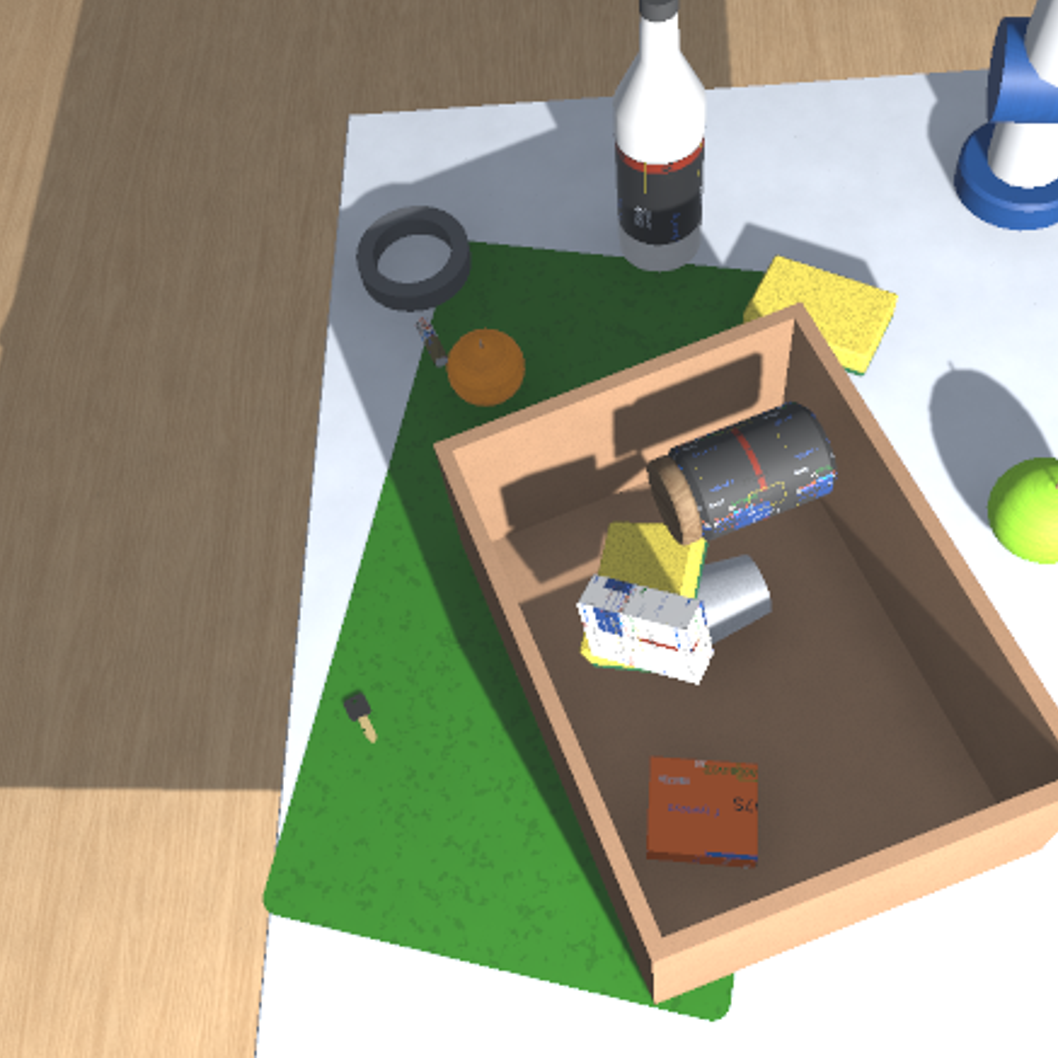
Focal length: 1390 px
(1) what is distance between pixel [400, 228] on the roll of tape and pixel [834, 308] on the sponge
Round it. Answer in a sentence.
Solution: It comes to 0.41 m.
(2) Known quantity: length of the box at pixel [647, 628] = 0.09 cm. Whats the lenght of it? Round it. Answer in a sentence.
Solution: I think there's been a mix-up: it looks like 0.09 m, not 0.09 cm.
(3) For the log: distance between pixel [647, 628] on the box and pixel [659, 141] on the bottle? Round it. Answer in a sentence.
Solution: I get 0.42 m.
